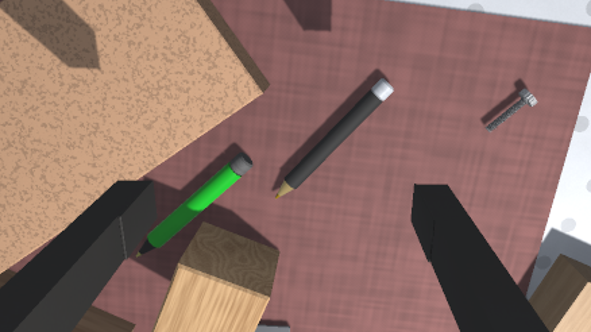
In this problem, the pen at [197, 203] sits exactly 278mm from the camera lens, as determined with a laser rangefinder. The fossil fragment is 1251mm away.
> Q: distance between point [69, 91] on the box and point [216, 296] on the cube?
It comes to 133mm.
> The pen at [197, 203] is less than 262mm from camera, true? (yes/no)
no
